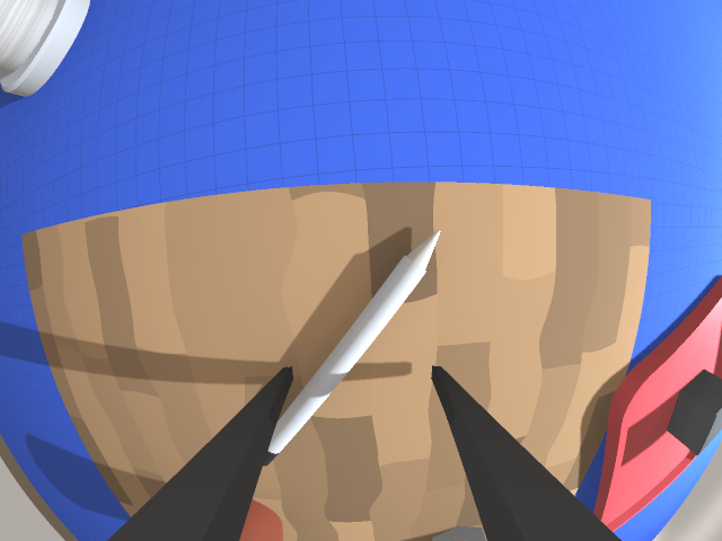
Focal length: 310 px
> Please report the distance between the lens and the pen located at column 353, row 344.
about 115 mm
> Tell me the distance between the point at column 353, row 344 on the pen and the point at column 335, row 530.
about 151 mm
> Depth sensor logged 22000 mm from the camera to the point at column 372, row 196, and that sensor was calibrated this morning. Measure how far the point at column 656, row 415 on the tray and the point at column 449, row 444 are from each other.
about 197 mm
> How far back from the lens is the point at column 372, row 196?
Roughly 115 mm. The 22000 mm figure must have the wrong number or unit.
